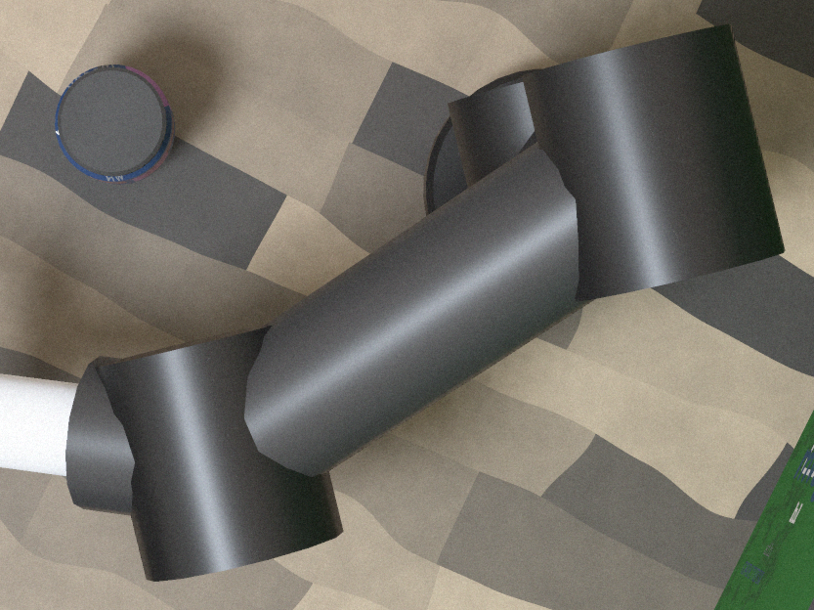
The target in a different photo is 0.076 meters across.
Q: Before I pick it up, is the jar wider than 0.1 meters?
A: Nope.
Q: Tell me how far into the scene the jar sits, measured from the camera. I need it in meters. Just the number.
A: 1.72
